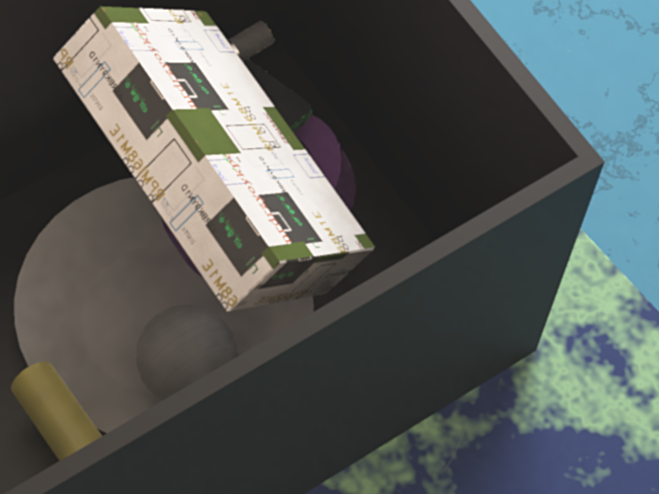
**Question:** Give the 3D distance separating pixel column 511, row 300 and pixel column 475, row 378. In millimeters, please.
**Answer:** Approx. 91 mm.

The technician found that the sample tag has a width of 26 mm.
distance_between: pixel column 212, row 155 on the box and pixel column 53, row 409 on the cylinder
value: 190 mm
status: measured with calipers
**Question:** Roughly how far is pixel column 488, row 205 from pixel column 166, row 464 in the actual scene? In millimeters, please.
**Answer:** Approx. 256 mm.

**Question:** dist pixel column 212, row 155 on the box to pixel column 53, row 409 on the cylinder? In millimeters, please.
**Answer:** 190 mm.

